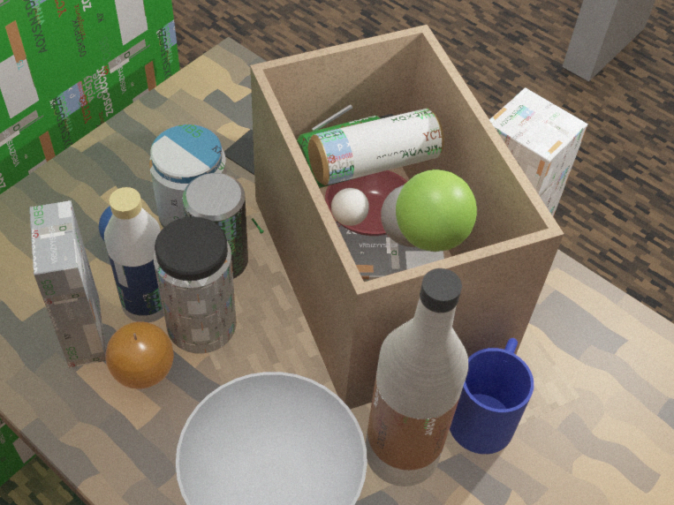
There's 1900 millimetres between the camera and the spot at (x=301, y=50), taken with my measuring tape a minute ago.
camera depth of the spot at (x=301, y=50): 1900 millimetres
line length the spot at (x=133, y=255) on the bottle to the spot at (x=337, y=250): 169 millimetres
